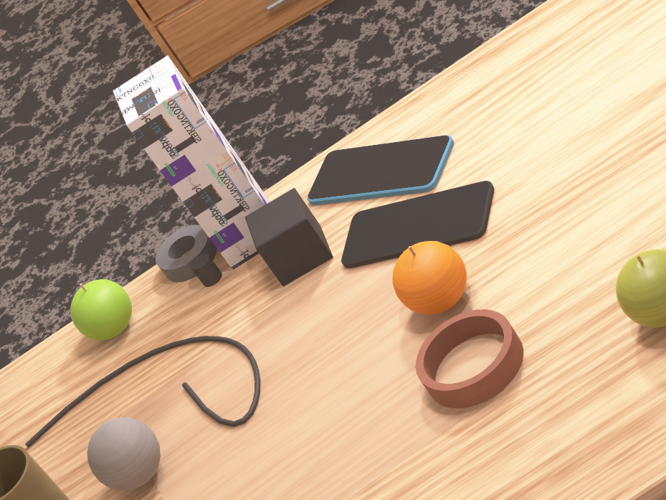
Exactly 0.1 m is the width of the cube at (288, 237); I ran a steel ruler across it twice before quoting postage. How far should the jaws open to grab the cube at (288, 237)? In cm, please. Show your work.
Real size ≈ 10.0 cm (your figure)
No estimate is needed, so the answer is 10.0 cm.
